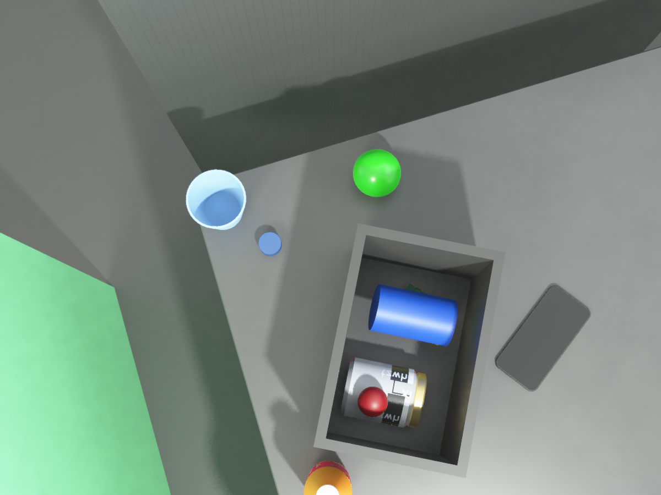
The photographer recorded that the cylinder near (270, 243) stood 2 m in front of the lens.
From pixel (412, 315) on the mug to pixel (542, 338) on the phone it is 0.33 m.
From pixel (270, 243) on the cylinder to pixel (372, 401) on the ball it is 0.41 m.
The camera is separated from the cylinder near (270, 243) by 2 m.
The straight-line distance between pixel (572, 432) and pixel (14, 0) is 2.3 m.
